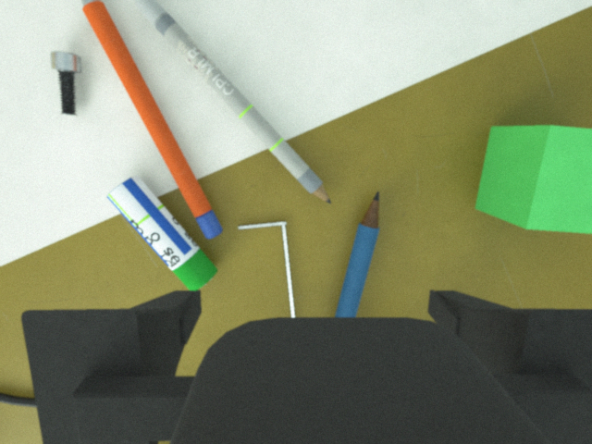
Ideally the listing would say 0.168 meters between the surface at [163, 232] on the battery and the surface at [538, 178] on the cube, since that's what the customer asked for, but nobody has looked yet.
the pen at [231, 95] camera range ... 0.18 meters
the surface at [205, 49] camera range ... 0.183 meters
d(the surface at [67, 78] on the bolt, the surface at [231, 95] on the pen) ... 0.077 meters
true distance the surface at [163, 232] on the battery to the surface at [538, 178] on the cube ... 0.174 meters
